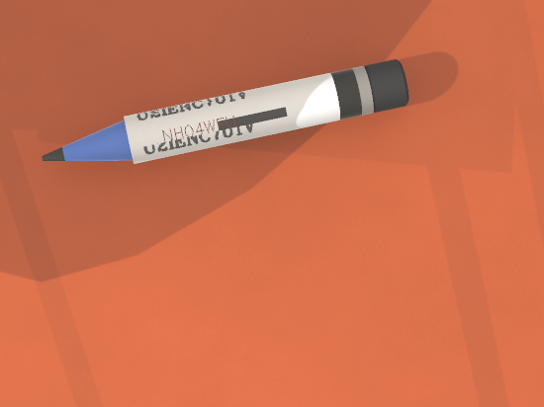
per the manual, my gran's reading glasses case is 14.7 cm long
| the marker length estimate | 12.9 cm |
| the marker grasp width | 1.7 cm |
